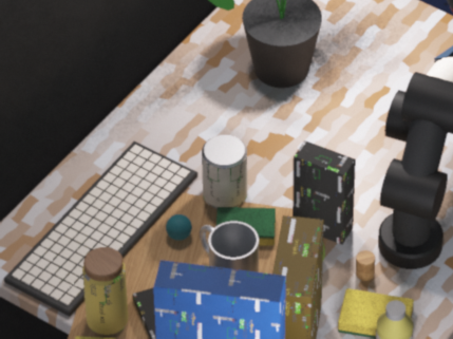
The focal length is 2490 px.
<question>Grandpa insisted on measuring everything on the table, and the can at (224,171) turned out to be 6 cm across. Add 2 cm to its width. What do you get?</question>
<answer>8 cm.</answer>
